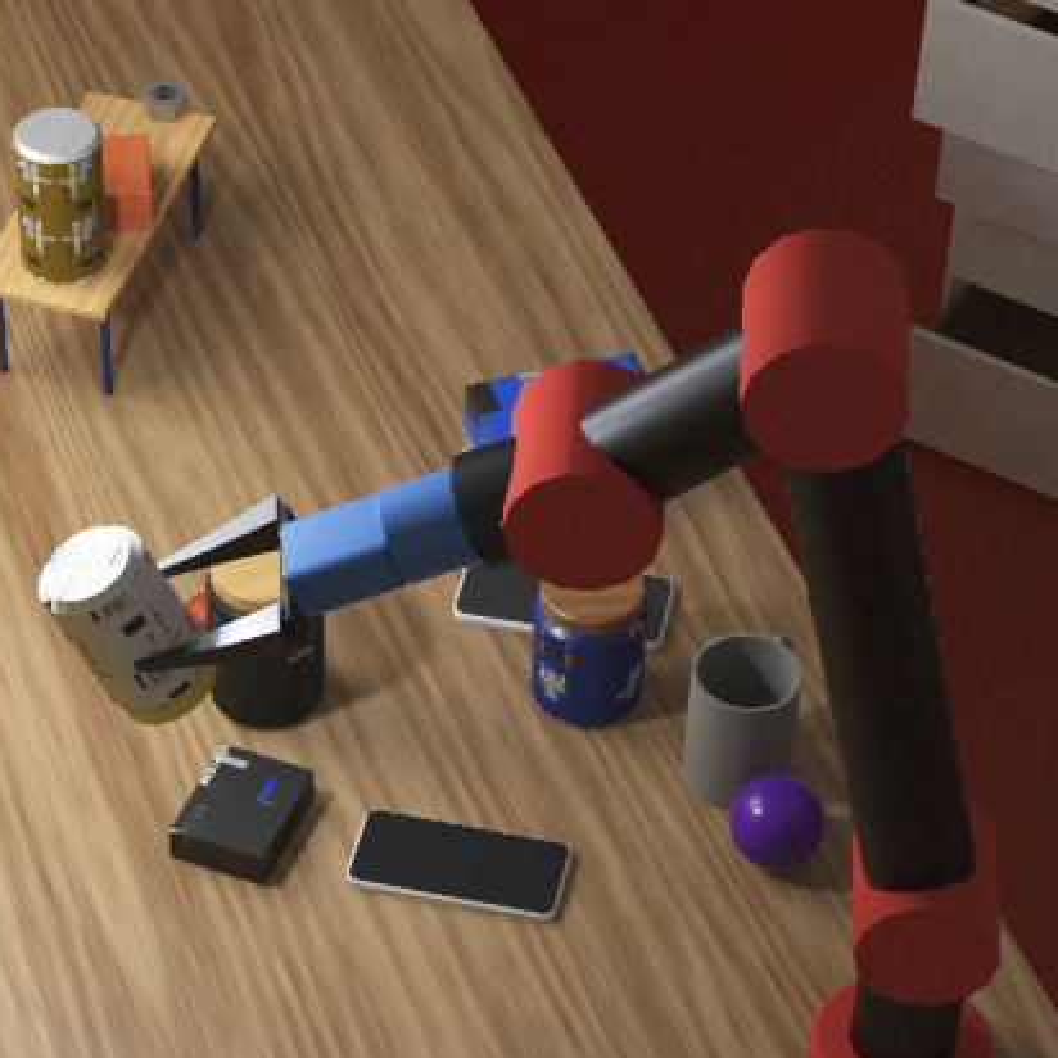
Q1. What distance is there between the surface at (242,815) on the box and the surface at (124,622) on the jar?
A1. around 42 centimeters

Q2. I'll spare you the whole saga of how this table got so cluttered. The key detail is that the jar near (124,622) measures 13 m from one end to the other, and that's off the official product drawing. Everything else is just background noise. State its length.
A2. I think there's been a mix-up: it looks like 13 centimeters, not 13 m.

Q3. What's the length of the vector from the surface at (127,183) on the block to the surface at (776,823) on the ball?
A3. around 75 centimeters

